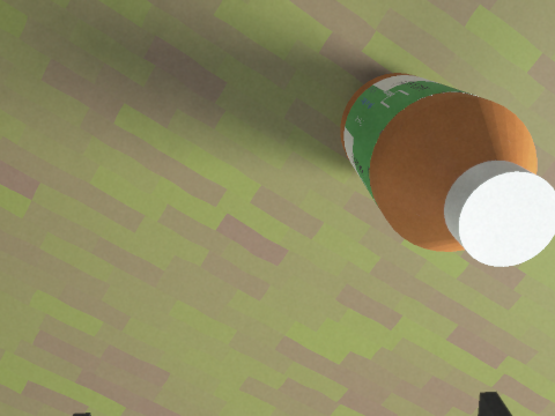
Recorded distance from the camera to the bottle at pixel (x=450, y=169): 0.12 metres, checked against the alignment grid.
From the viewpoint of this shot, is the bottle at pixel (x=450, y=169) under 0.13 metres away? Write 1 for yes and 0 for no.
1
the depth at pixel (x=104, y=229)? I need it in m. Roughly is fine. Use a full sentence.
The distance between the lens and pixel (x=104, y=229) is 0.22 metres.
